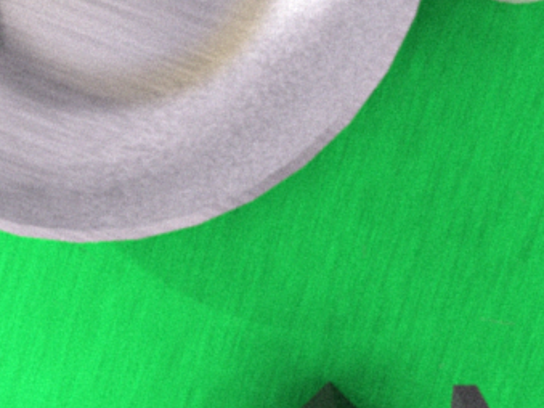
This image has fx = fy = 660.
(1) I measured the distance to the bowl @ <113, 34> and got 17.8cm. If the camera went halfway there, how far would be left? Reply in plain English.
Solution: It works out to 8.9cm.
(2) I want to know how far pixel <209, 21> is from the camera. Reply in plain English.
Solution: 17.8cm from the camera.
